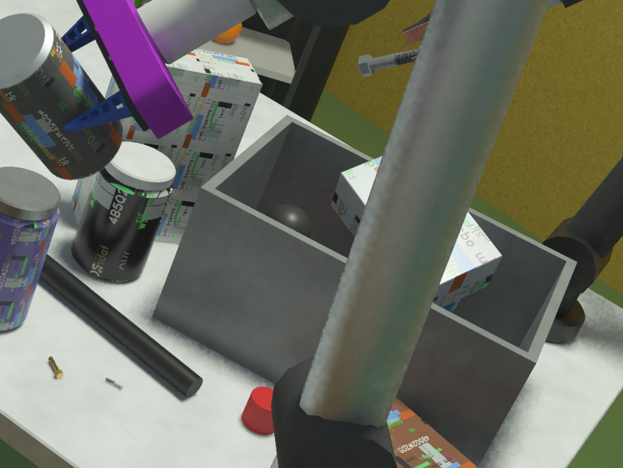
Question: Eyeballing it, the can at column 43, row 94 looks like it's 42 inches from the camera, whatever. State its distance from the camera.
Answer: Around 36 inches

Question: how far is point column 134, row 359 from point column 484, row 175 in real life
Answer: Around 118.4 inches

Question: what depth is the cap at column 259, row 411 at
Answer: Around 52.7 inches

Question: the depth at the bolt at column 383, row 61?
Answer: Around 68.1 inches

